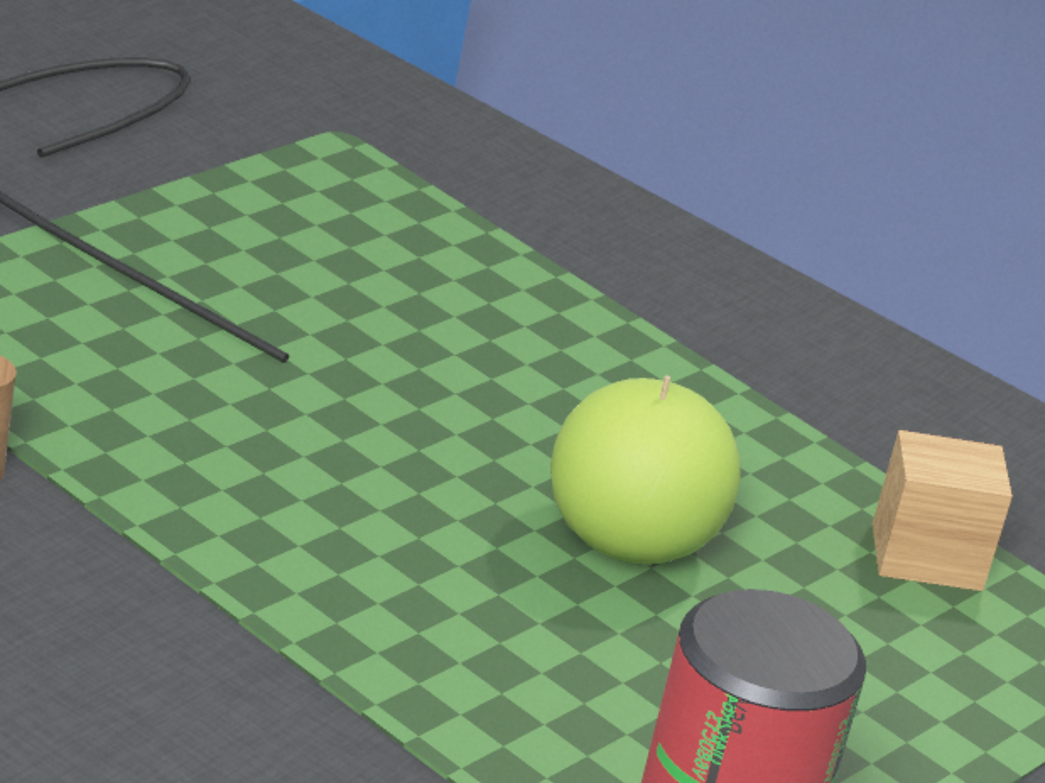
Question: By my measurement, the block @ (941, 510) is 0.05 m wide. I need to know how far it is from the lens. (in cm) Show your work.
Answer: True size ≈ 5.0 cm (as stated)
Opposite edges: (879, 501), (1003, 520)
Size in the image = √((1003 - 879)² + (520 - 501)²) = 125 px
Focal length ≈ 3390 px
Distance = focal length × true size / size in the image = 3390 × 5.0 / 125 = 135.6 cm
